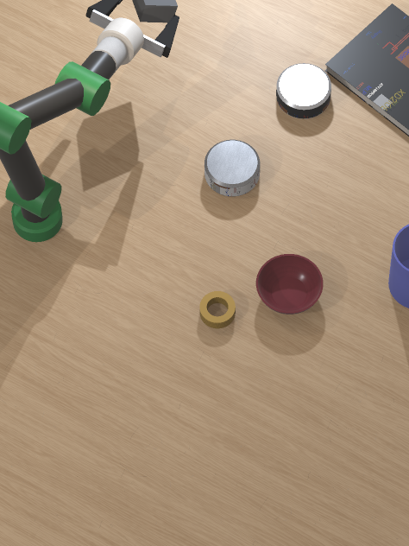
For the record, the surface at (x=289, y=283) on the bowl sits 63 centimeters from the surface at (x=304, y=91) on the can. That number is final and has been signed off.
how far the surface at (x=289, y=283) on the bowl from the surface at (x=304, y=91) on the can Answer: 63 centimeters
